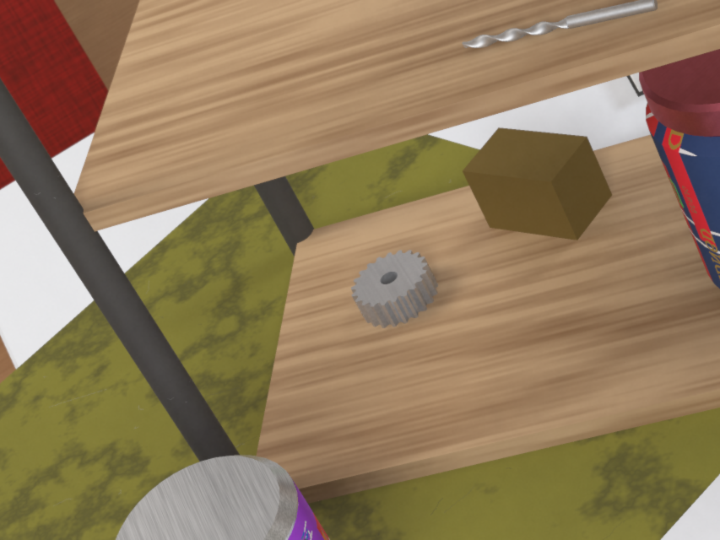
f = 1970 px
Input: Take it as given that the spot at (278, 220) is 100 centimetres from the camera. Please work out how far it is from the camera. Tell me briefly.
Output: Depth: 100 centimetres.
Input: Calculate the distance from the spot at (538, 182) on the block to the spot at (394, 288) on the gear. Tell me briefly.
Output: 8.4 centimetres
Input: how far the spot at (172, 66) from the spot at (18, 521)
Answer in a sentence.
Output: It comes to 24.7 centimetres.
